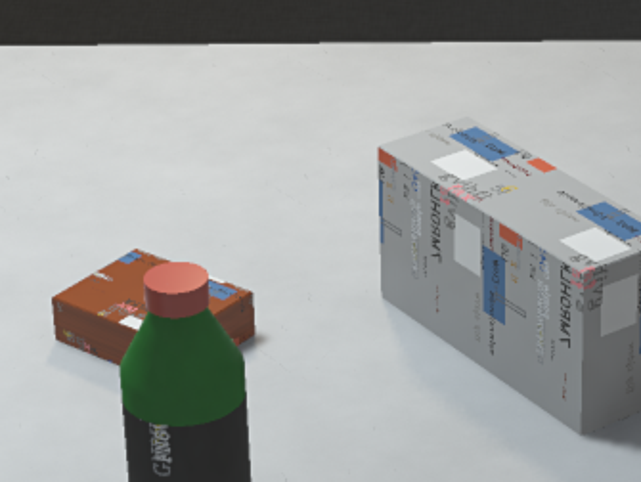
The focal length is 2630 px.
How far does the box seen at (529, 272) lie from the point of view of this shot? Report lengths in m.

about 1.36 m

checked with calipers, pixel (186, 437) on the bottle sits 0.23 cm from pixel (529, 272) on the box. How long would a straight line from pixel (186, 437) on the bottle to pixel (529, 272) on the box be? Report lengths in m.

I think there's been a mix-up: it looks like 0.23 m, not 0.23 cm.

